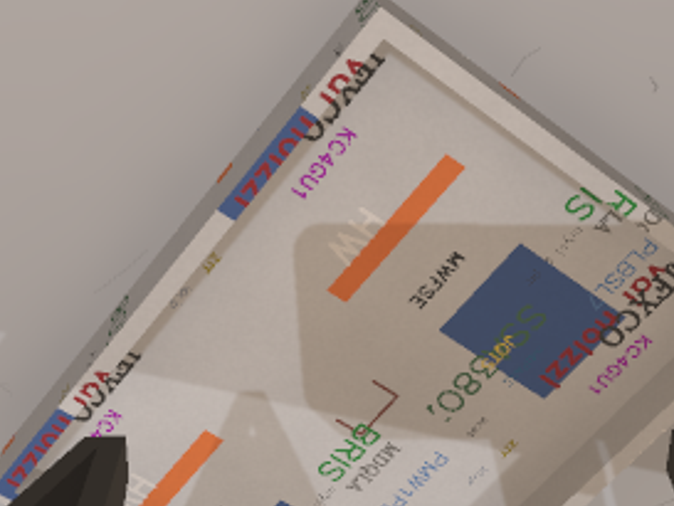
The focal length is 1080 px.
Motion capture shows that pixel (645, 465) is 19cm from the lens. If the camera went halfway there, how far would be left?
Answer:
That comes to 9.5cm.
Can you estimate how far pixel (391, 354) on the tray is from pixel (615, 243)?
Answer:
It comes to 3.8cm.
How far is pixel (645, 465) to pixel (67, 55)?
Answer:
11.8cm
